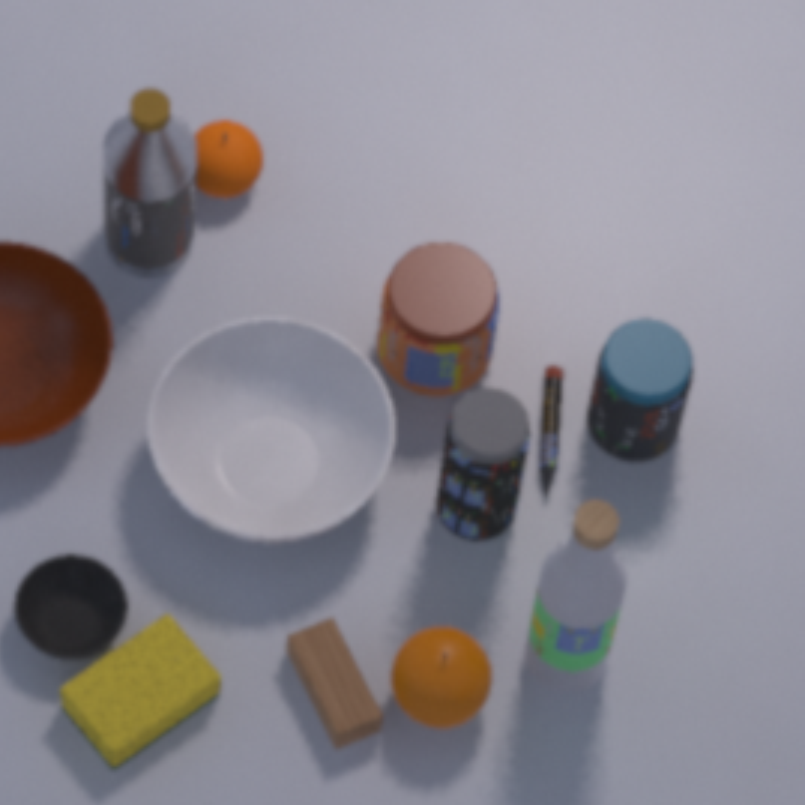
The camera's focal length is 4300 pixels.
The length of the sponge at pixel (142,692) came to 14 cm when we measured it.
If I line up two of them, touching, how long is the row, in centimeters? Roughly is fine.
28 cm
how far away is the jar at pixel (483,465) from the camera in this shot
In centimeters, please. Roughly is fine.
417 cm
